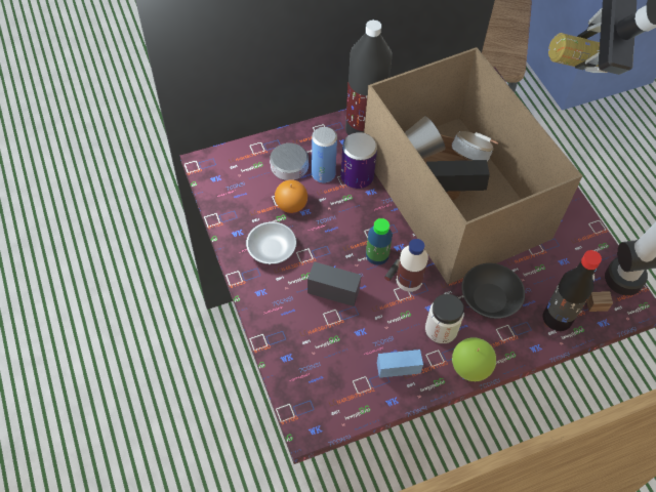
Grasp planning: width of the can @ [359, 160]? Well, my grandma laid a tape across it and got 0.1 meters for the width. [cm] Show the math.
True size = 10.0 cm (your figure)
There's nothing to calculate: the width is 10.0 cm.
